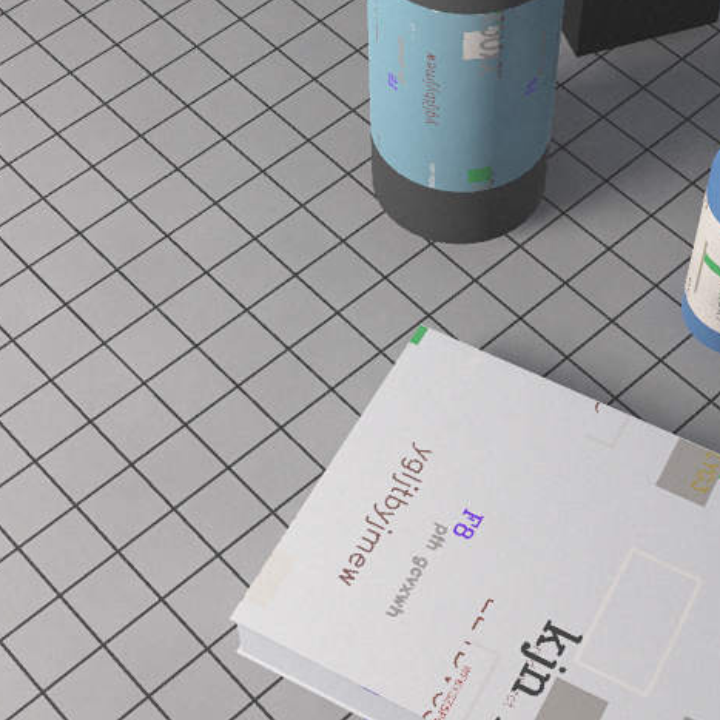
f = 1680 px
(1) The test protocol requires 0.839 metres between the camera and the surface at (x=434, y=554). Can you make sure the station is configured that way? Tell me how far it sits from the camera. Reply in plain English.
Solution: The surface at (x=434, y=554) has a depth from the camera of 0.692 metres.
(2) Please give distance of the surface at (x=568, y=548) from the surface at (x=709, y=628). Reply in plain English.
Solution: A string stretched from the surface at (x=568, y=548) to the surface at (x=709, y=628) would measure 0.065 metres.
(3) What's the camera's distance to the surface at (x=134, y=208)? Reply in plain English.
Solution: The camera sees the surface at (x=134, y=208) at a depth of 0.84 metres.
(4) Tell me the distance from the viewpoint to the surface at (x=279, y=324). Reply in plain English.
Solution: The depth of the surface at (x=279, y=324) is 0.798 metres.
